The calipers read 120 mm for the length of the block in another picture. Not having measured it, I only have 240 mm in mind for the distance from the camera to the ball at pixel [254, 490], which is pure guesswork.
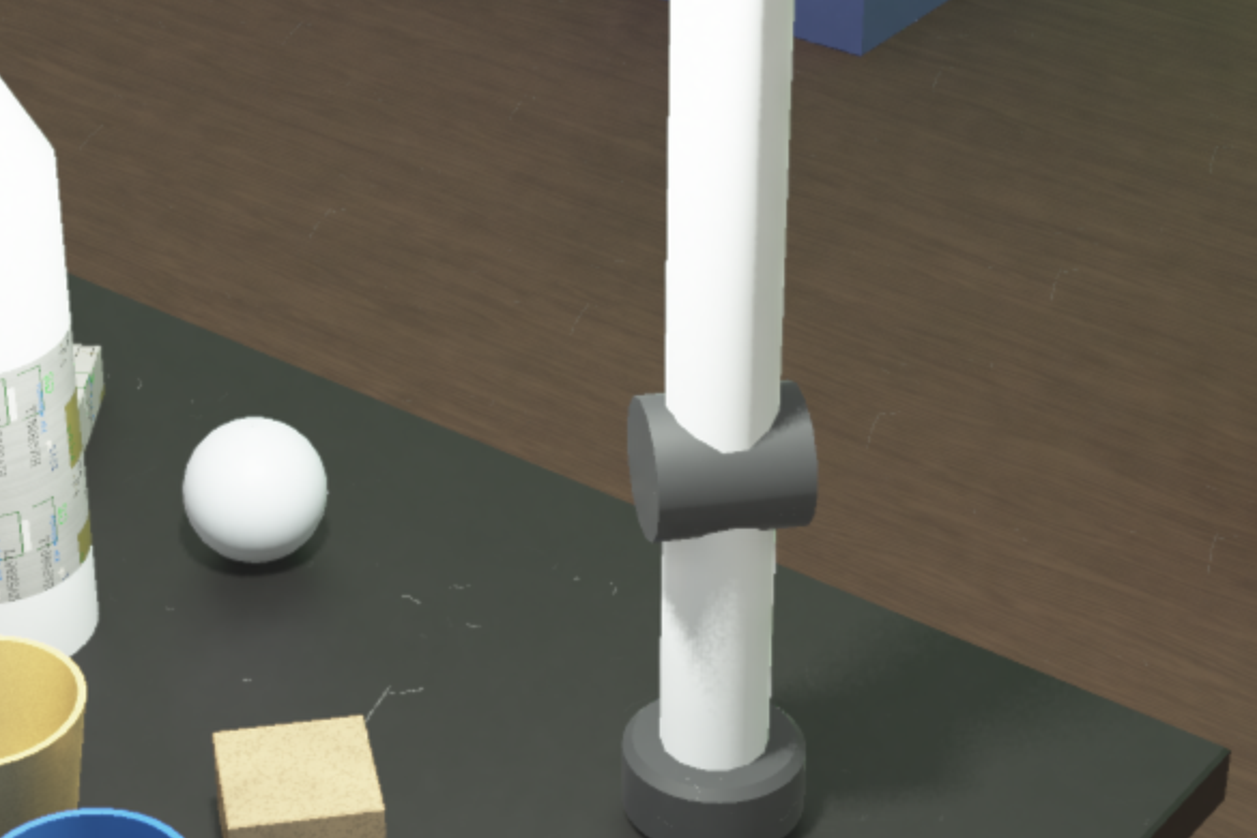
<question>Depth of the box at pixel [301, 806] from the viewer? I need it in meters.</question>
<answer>1.2 metres.</answer>
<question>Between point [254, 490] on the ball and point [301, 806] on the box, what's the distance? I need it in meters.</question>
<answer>0.21 metres.</answer>
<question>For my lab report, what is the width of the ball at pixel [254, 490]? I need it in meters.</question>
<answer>0.06 metres.</answer>
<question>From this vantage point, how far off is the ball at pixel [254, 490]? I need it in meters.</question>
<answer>1.38 metres.</answer>
